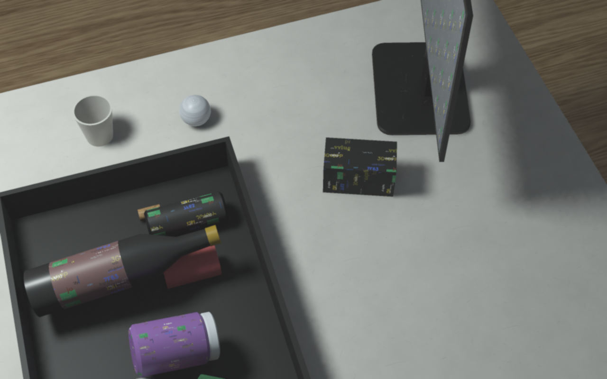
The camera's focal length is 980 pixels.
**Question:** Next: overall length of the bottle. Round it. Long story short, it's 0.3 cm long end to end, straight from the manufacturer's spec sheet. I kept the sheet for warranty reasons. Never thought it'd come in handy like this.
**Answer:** 0.3 cm can't be right. It looks like about 0.3 m.

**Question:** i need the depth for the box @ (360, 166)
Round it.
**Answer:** 1.6 m

